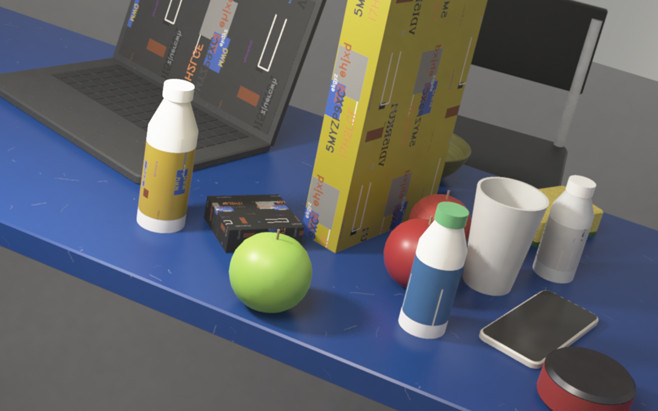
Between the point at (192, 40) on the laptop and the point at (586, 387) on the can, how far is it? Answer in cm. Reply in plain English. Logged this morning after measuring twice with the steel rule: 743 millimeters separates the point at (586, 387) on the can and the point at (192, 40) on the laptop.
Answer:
Straight line: 74.3 cm.
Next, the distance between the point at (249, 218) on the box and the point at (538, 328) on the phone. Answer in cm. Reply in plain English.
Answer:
Straight line: 31.7 cm.
